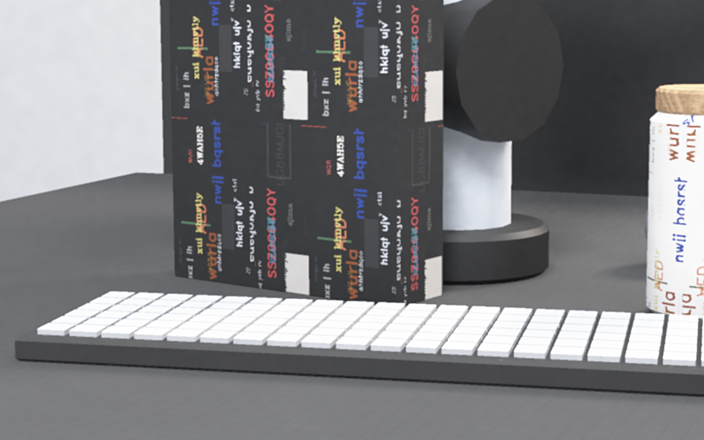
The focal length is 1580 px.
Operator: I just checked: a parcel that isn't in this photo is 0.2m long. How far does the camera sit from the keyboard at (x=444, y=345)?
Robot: 0.837m
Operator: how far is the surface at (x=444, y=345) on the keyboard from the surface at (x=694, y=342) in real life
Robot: 0.134m
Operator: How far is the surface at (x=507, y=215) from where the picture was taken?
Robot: 1.136m
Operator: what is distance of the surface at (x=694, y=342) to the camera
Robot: 0.842m
